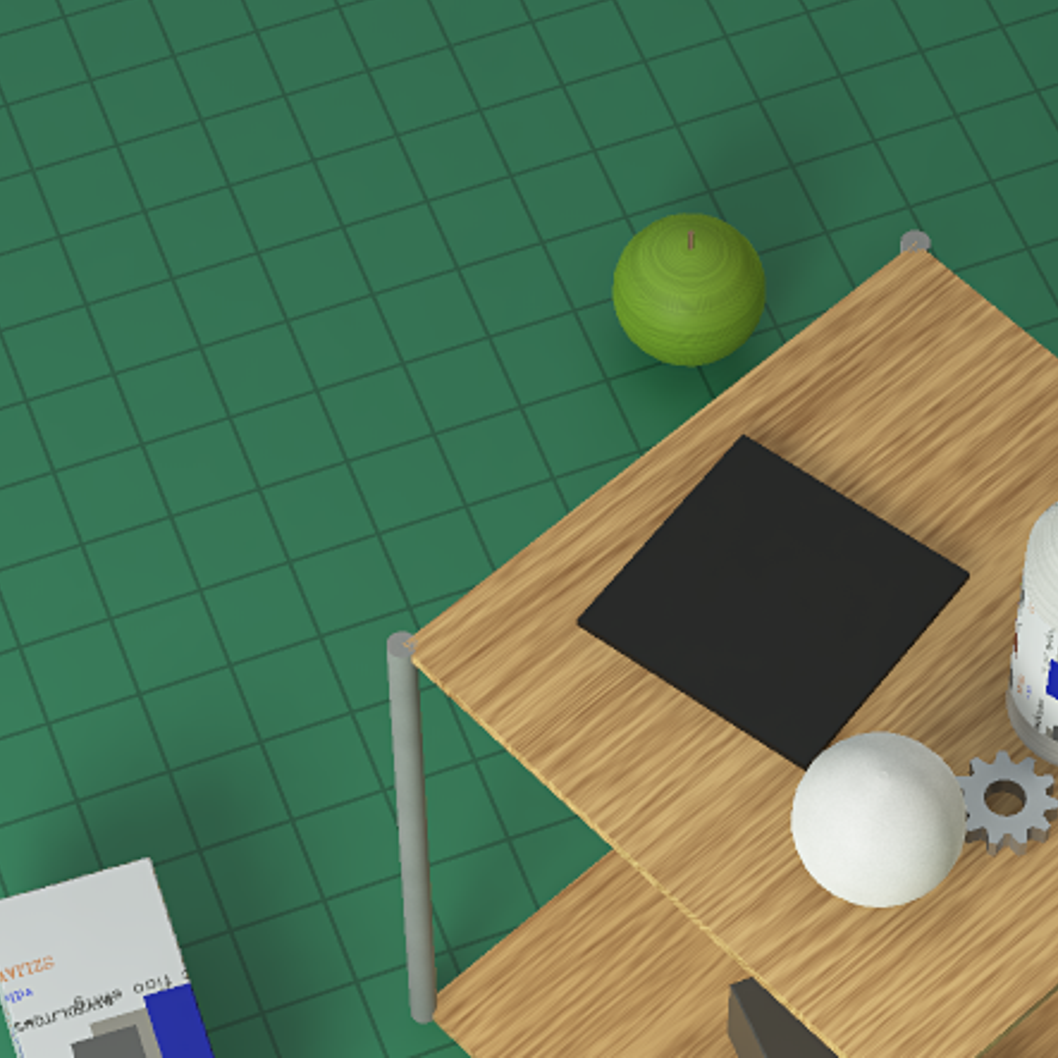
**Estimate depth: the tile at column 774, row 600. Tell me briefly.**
Looks like 1.64m.

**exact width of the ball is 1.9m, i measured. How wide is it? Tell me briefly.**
It looks closer to 0.06m, so I'd double-check that 1.9m.

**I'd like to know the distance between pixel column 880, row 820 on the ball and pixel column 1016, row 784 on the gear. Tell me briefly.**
0.08m

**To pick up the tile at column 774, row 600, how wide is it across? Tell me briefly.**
0.1m, roughly.

